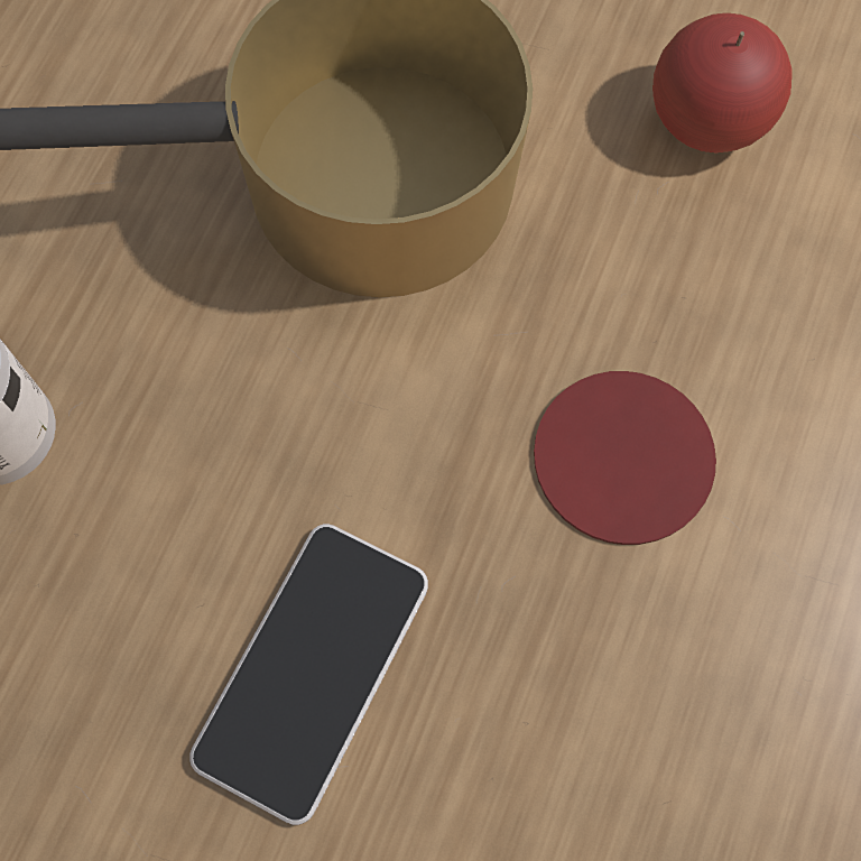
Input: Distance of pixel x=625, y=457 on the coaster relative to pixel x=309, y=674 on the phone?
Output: 0.216 m
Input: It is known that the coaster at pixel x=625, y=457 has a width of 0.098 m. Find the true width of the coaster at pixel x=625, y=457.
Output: 0.098 m
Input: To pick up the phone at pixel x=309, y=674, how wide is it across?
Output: 0.069 m
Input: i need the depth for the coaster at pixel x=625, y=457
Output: 0.643 m
